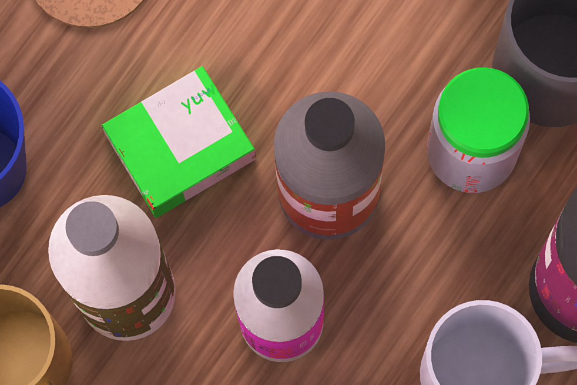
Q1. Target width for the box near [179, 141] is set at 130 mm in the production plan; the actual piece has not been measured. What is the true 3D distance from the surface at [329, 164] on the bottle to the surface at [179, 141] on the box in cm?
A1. about 16.2 cm

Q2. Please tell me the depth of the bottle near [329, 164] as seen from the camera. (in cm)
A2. about 114.4 cm

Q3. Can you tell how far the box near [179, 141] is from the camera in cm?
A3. about 127.7 cm

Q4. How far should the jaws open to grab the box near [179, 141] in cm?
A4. about 8.2 cm

